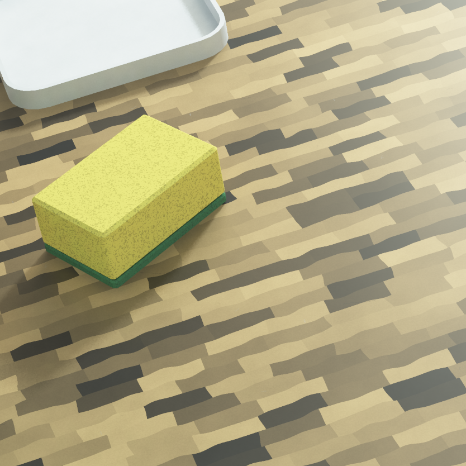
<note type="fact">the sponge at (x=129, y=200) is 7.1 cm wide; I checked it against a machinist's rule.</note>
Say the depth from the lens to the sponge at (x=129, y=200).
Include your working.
Physical size = 7.1 cm (your figure)
Opposite edges: (93, 152), (169, 246)
Size in pixels = sqrt((169 - 93)^2 + (246 - 152)^2) = 121 px
Focal length ≈ 1720 px
Distance from the camera = focal length * physical size / size in pixels = 1720 * 7.1 / 121 = 100.9 cm
